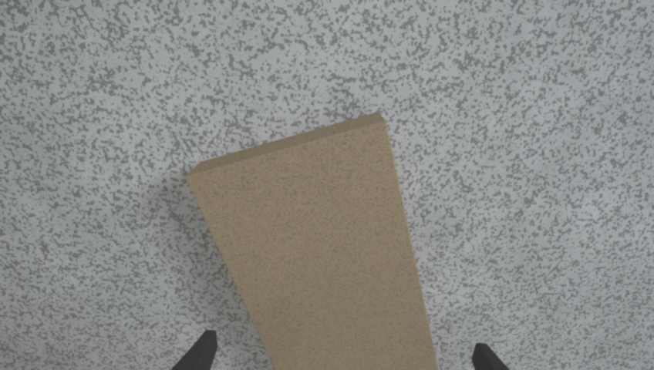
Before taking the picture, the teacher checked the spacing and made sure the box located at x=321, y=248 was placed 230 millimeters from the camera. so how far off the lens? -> 230 millimeters
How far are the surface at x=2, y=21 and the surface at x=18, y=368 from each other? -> 300 millimeters
